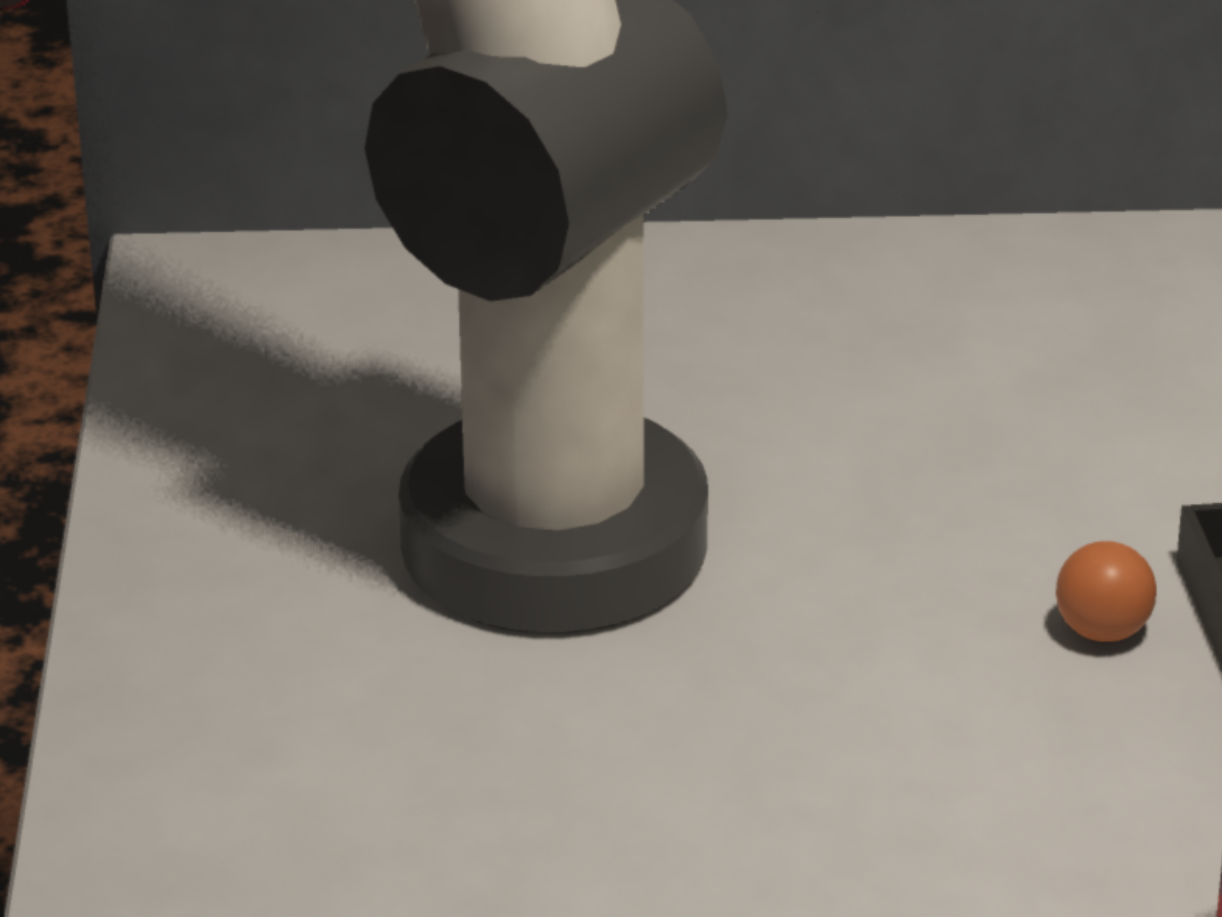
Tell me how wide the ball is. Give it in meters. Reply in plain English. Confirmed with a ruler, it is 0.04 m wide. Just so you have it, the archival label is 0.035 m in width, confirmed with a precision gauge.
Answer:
0.04 m
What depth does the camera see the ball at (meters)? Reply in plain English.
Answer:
That's 1.45 m.
